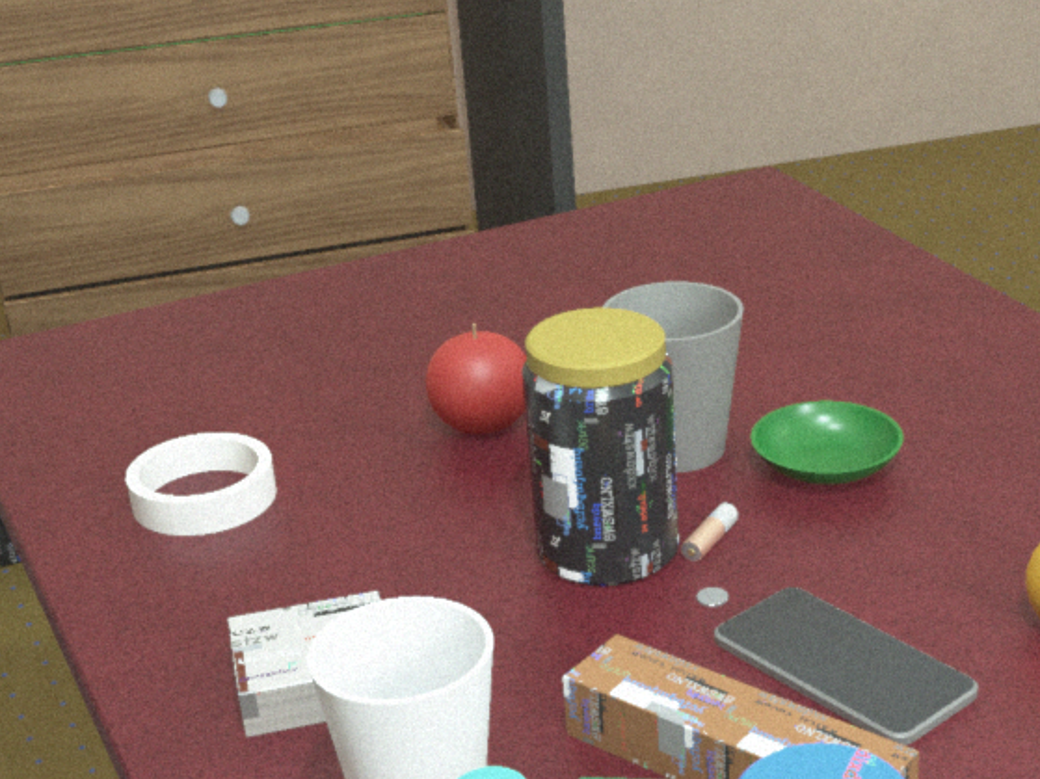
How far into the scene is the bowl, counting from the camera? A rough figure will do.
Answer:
about 120 cm
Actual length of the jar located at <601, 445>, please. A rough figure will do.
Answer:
about 16 cm
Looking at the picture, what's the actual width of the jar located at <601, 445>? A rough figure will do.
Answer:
about 8 cm
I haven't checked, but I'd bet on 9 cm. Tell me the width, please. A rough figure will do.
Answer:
about 8 cm
